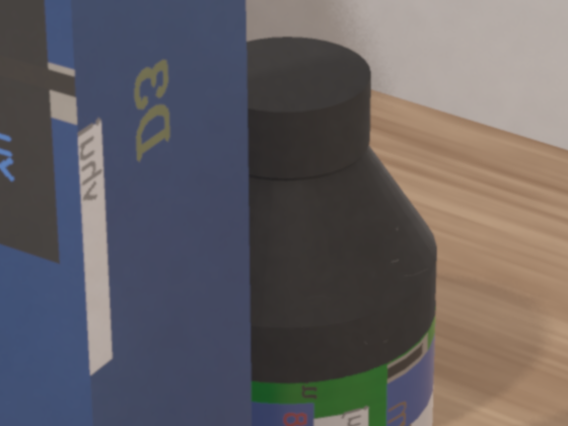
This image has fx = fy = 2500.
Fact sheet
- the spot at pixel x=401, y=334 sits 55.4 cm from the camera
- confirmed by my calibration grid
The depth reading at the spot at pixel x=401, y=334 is 55.4 cm.
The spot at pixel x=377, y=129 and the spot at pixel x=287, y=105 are 30.3 cm apart.
